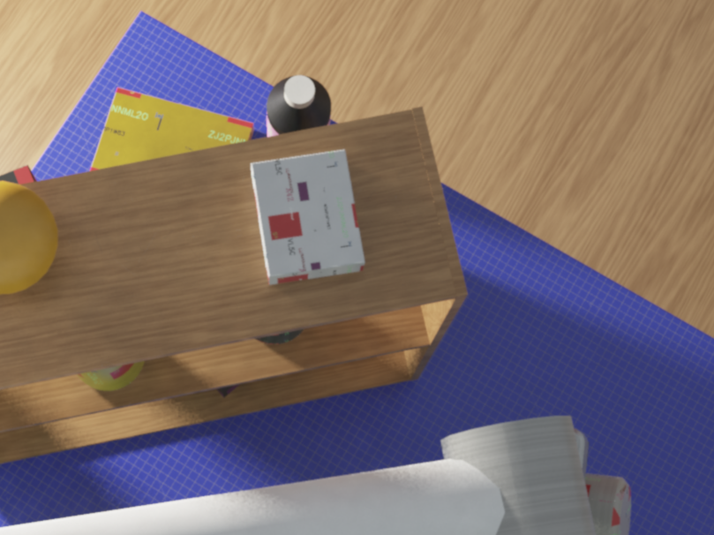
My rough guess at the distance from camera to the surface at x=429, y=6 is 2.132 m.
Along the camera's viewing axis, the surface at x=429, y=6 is 2.331 m out.
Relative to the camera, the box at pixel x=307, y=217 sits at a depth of 1.011 m.
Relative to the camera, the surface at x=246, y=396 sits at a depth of 1.388 m.
